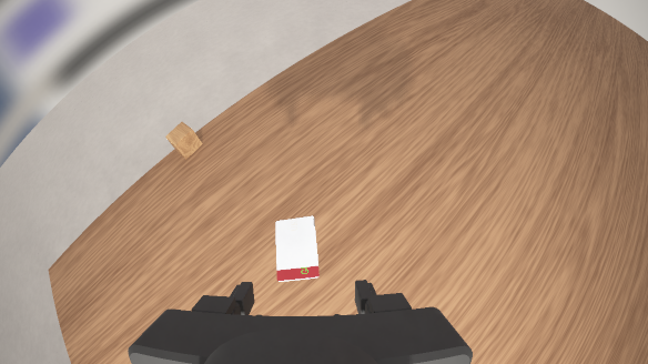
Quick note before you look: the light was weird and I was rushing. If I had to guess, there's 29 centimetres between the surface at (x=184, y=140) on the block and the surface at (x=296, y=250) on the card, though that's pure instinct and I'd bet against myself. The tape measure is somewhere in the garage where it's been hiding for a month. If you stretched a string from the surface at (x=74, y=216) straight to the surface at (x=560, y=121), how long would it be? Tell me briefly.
I get 273.2 centimetres.

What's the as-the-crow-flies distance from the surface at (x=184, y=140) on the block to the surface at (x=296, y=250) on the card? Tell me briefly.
It comes to 27.7 centimetres.

